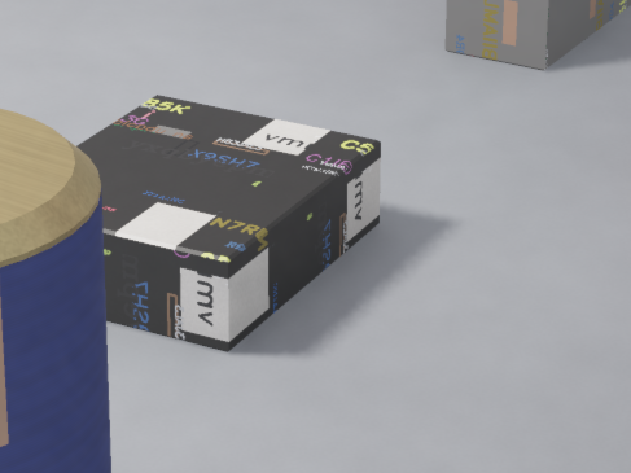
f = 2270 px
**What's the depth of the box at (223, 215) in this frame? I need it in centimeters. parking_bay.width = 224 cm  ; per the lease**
About 57.7 centimetres.

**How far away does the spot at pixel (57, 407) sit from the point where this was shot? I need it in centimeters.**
The spot at pixel (57, 407) sits about 36.2 centimetres away.

